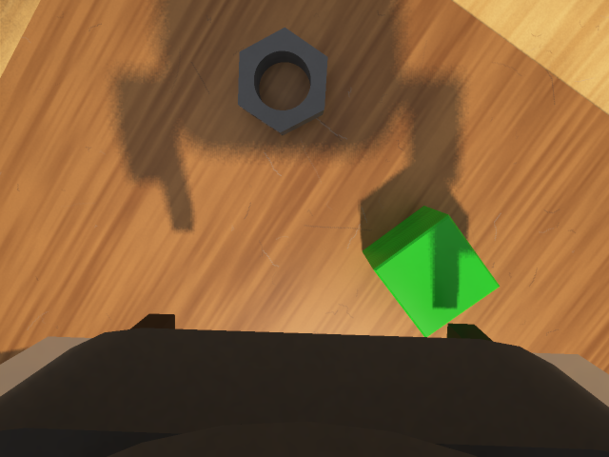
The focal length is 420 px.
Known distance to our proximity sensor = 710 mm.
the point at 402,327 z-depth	184 mm.
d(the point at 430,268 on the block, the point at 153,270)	115 mm.
